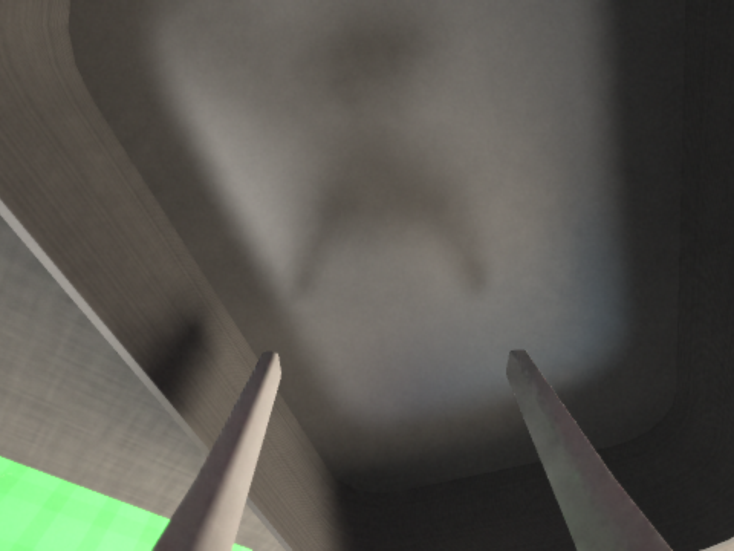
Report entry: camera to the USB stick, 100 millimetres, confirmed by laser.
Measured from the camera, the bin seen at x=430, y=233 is 141 millimetres away.
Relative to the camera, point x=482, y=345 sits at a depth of 165 millimetres.
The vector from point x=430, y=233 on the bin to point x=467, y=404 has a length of 89 millimetres.
